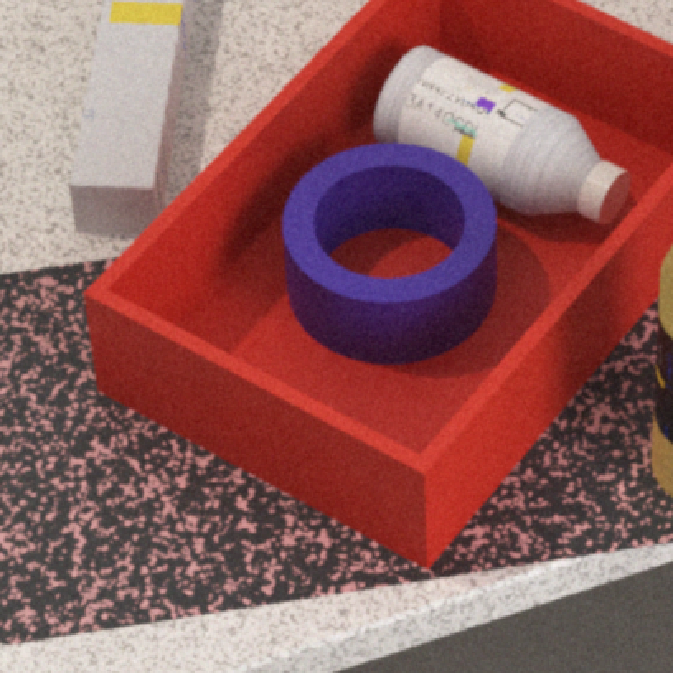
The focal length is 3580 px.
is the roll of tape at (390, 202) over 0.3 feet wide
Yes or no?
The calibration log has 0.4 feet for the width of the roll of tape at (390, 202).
Yes
